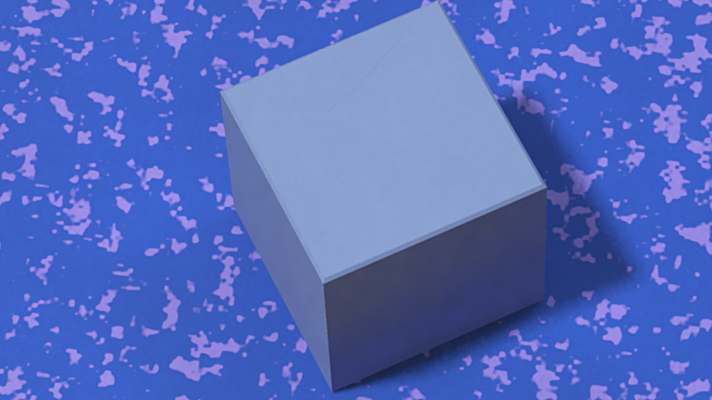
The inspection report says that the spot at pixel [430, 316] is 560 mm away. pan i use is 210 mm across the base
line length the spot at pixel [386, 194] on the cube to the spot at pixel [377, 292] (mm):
14
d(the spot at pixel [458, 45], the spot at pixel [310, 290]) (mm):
41
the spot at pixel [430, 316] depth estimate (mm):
560
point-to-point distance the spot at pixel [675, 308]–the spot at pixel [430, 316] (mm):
38
